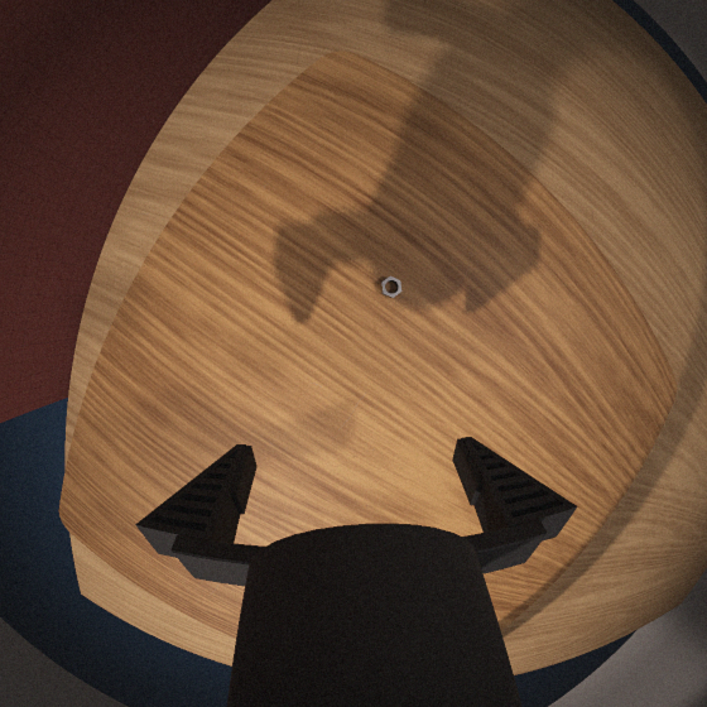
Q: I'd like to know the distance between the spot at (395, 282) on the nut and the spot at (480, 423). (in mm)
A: 96 millimetres
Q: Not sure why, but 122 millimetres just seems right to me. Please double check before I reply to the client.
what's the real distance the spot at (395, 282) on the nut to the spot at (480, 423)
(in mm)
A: 96 millimetres
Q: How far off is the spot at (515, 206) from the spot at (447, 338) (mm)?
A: 95 millimetres
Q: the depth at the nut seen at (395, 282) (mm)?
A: 153 millimetres
